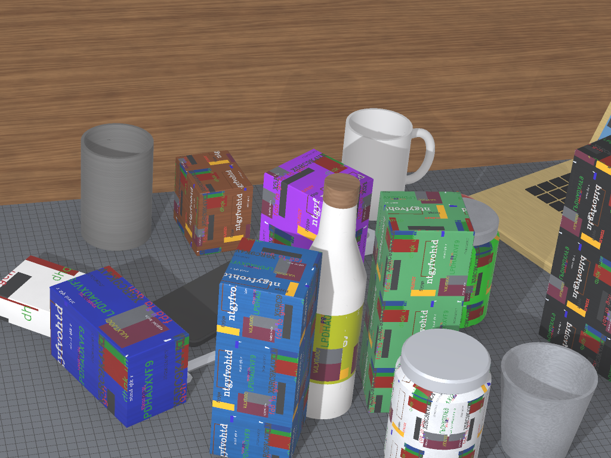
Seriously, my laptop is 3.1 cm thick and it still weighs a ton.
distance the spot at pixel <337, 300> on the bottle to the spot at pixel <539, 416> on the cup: 20 cm
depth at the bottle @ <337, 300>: 130 cm
